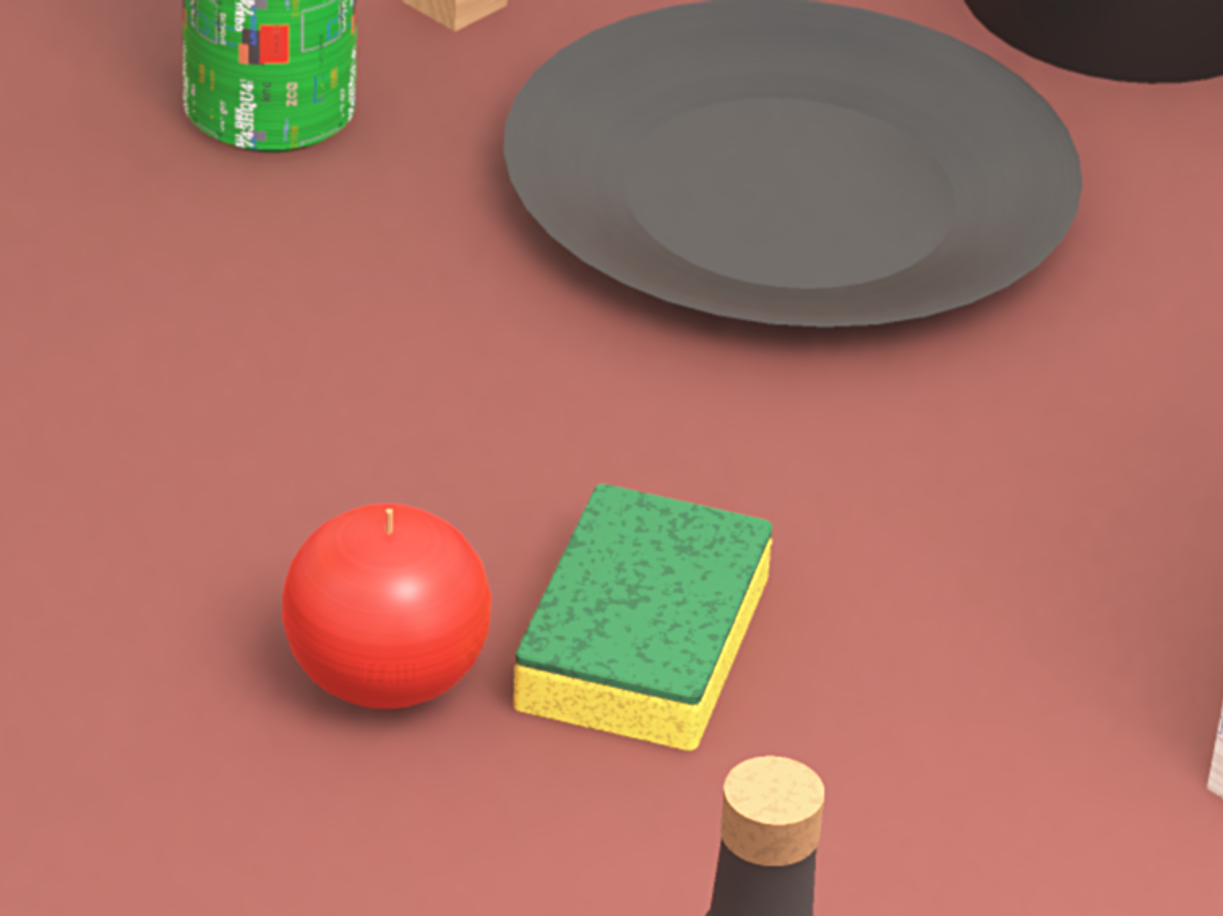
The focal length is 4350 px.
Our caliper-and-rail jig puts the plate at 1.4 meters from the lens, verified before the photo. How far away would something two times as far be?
2.8 meters
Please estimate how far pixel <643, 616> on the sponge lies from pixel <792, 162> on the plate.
approximately 0.26 meters
